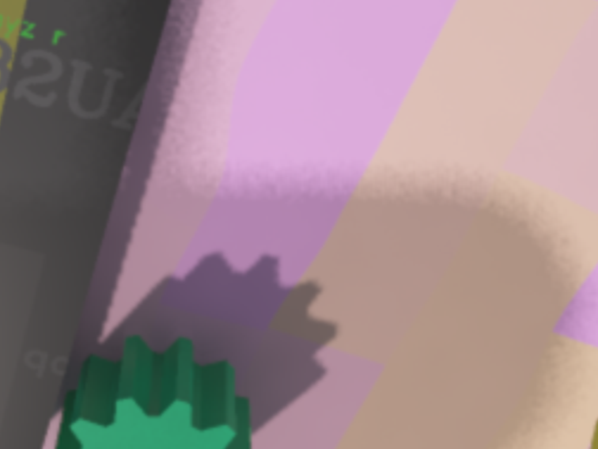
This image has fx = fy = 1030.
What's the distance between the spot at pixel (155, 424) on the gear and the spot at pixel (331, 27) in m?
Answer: about 0.074 meters
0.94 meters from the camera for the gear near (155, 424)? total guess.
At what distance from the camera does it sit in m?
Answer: about 0.181 meters
